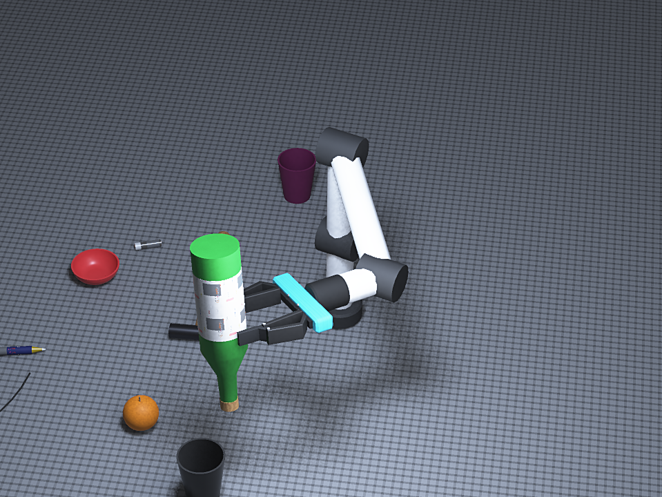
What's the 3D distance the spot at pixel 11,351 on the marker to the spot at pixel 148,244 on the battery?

Approx. 0.37 m

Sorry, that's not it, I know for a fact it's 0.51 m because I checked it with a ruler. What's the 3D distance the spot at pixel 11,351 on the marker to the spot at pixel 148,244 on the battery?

0.51 m

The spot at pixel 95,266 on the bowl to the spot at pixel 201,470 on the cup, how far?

Approx. 0.81 m

